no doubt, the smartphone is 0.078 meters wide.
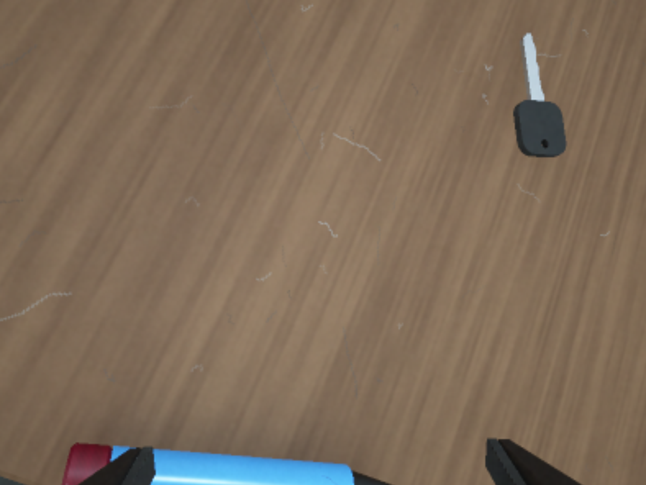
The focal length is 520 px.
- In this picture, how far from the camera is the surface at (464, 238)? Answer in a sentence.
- It's roughly 0.206 meters from the lens.
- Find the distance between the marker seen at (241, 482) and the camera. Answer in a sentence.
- The camera is 0.144 meters from the marker seen at (241, 482).
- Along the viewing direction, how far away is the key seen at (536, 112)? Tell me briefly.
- Looks like 0.228 meters.
